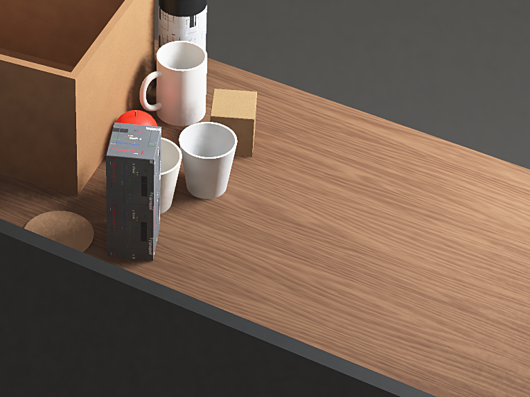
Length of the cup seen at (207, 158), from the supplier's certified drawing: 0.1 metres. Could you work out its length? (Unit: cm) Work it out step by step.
Real size = 10.0 cm, as given
There's nothing to calculate: the length is 10.0 cm.
